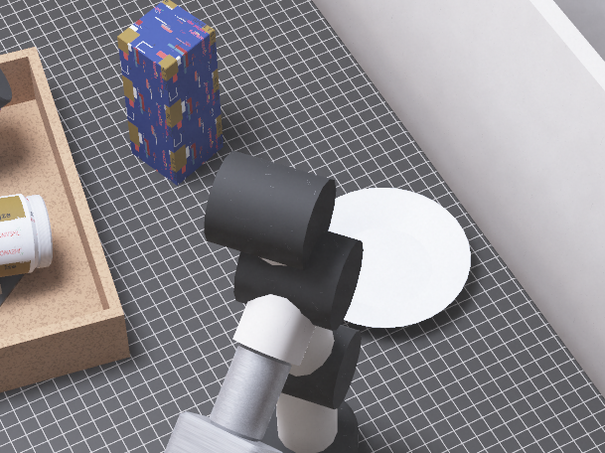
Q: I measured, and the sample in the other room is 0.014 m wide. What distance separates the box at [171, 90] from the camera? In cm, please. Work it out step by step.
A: Physical span ≈ 9.9 cm
Edge pixels: (125, 97), (218, 86)
Span in pixels = √((218 − 125)² + (97 − 86)²) = 94 px
Focal length ≈ 2030 px
Depth = focal length × physical span / span in pixels = 2030 × 9.9 / 94 = 213.8 cm
